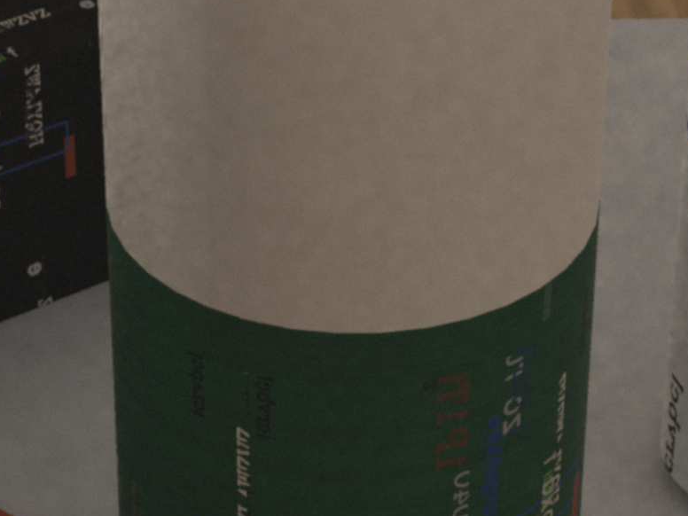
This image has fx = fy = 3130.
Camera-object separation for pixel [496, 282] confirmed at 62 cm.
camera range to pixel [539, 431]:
65.2 cm.
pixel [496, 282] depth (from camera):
62 cm.
